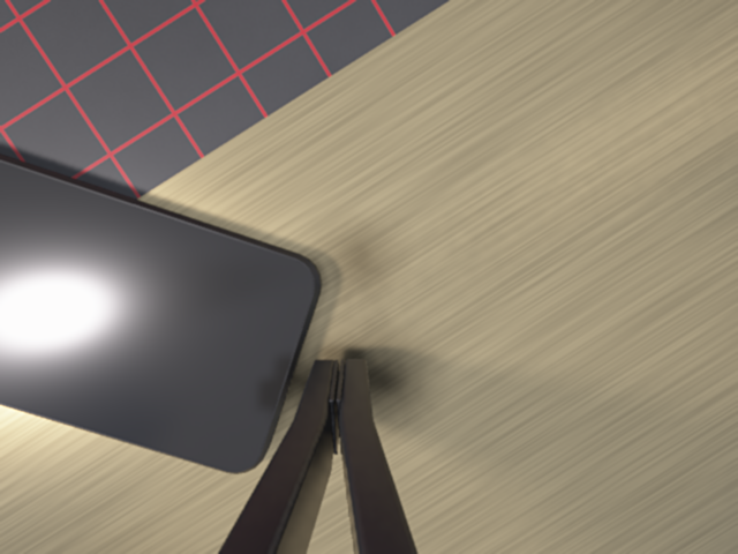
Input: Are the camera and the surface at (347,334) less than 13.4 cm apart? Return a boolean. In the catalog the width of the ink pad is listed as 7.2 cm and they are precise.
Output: True.
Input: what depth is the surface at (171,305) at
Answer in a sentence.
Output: It's about 10.5 cm away.
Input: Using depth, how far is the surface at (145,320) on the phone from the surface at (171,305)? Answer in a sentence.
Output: The distance is about 0.9 cm.
